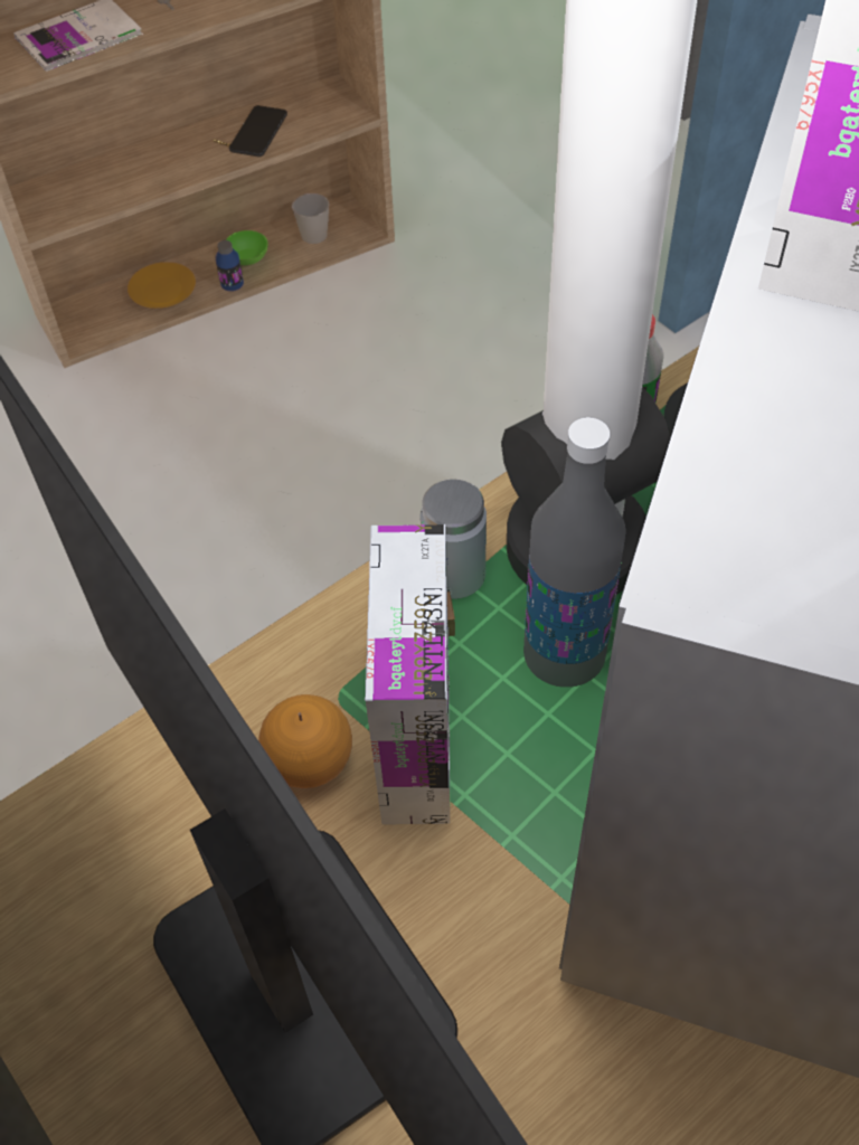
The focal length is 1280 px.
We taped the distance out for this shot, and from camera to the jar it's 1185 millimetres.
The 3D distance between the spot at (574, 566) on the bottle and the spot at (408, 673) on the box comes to 180 millimetres.
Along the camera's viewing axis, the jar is 1185 millimetres out.
